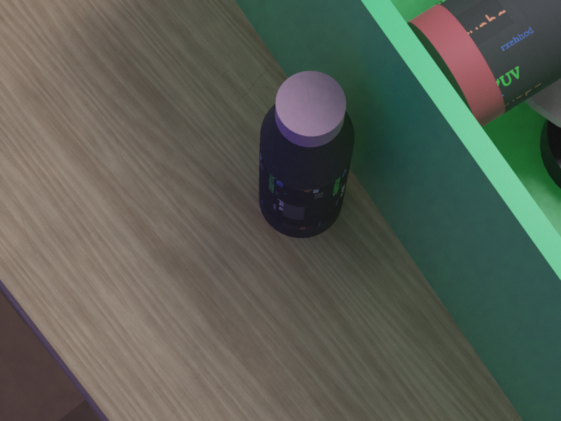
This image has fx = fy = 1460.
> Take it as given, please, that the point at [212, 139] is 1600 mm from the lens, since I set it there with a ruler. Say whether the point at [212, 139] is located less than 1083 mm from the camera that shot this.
No.
